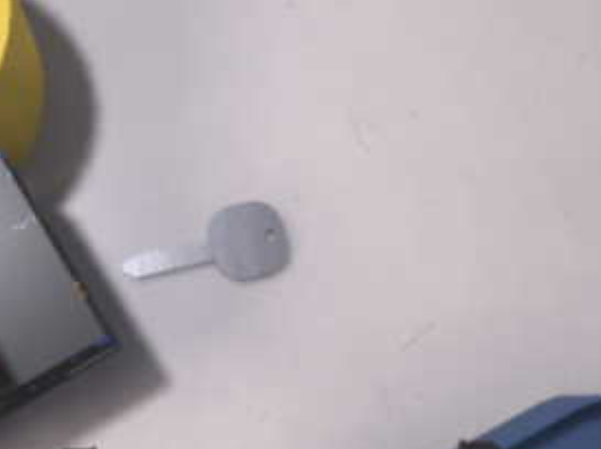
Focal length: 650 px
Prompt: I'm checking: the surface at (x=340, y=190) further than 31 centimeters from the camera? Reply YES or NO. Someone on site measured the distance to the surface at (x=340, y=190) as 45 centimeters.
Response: YES

